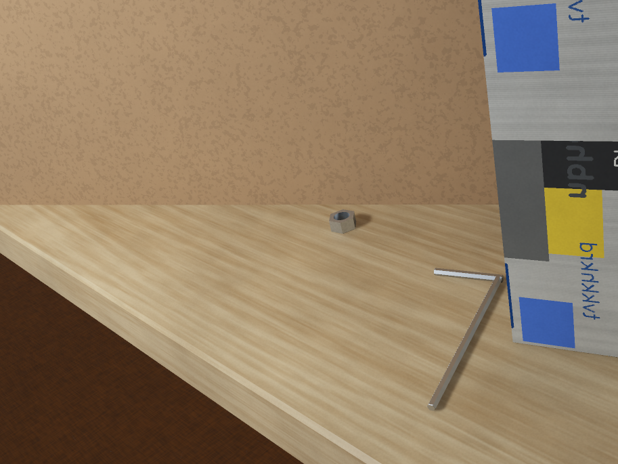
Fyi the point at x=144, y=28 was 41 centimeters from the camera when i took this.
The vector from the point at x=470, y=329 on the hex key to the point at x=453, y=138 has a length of 11 centimeters.
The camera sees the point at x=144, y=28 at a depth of 41 centimeters.
